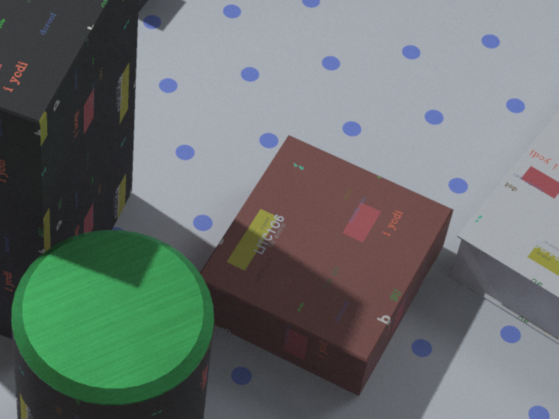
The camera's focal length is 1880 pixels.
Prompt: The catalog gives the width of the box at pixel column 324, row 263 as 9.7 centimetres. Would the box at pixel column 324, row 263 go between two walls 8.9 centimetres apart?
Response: nope

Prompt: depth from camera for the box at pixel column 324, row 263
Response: 93.2 centimetres

